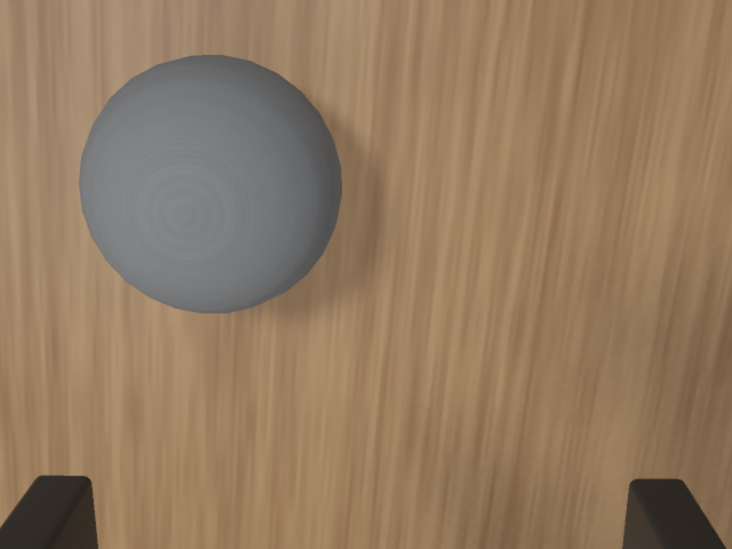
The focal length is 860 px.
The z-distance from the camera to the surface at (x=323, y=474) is 0.289 m.
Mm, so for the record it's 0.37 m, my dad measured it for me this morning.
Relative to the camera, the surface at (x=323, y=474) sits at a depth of 0.37 m.
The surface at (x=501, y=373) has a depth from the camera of 0.353 m.
